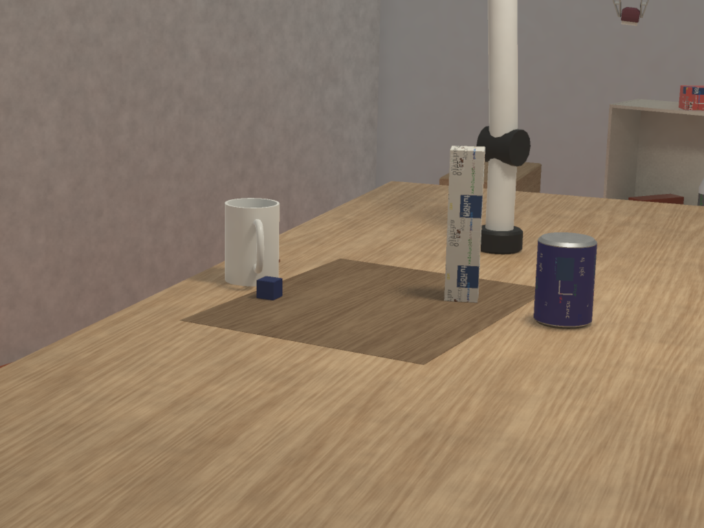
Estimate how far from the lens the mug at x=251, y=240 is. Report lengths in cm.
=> 178.8
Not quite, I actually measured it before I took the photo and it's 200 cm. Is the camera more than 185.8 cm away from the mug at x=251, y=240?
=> yes
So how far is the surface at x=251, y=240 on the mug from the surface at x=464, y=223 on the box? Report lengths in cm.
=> 33.2
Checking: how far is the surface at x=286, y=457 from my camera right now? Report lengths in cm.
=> 133
